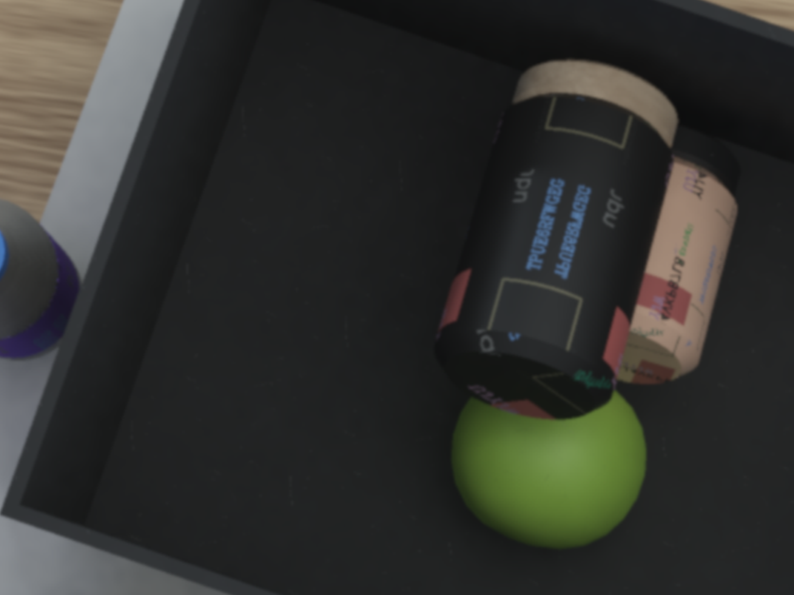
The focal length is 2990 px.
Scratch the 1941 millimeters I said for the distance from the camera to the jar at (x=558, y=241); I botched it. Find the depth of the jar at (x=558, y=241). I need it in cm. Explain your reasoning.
True size ≈ 14.0 cm
Endpoints: (511, 412), (609, 67)
Size in pixels = √((609 − 511)² + (412 − 67)²) = 359 px
Distance from the camera = focal length × true size / size in pixels = 2990 × 14.0 / 359 = 116.6 cm
